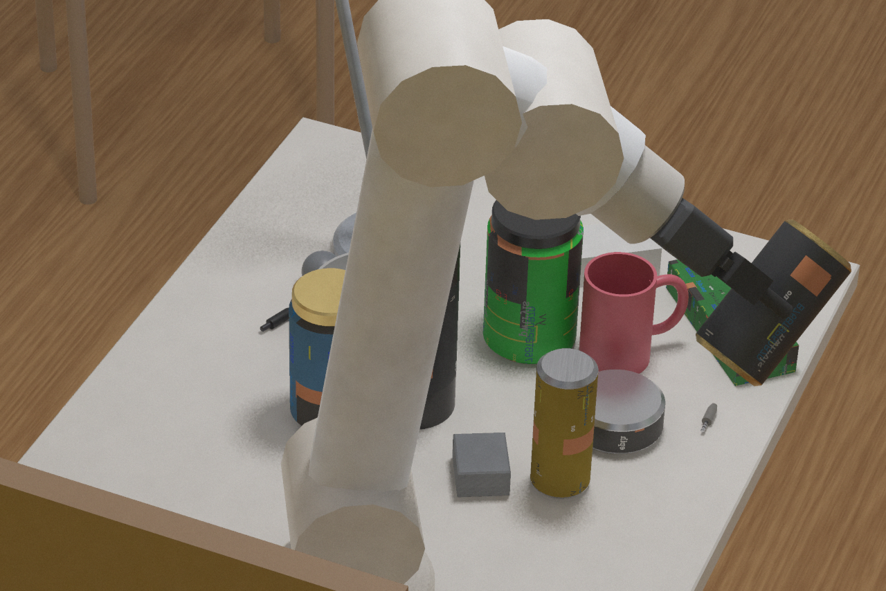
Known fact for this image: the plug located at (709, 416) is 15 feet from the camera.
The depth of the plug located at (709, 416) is 15 feet.
